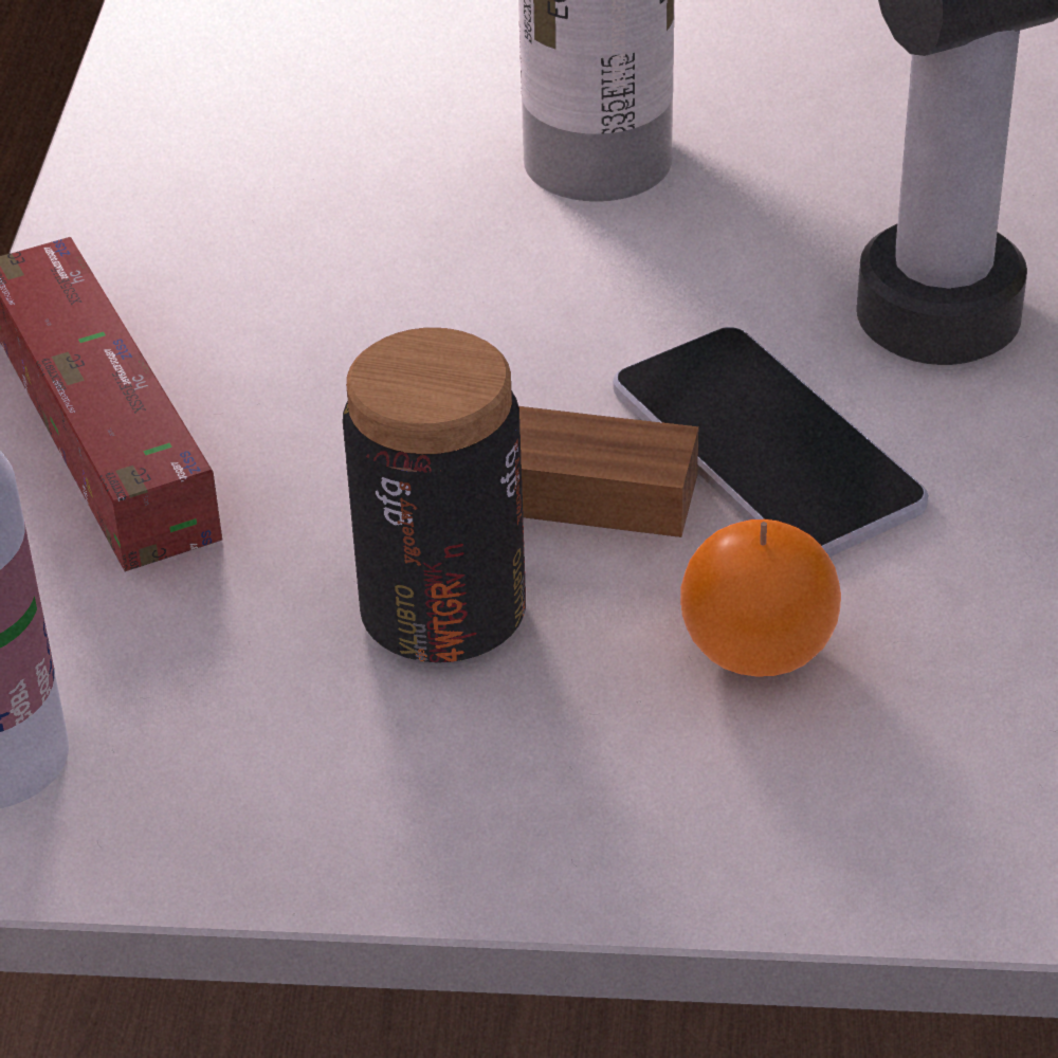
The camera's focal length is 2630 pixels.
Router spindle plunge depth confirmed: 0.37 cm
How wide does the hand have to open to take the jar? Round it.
Around 7 cm
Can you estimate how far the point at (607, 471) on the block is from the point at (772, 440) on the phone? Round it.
Around 9 cm
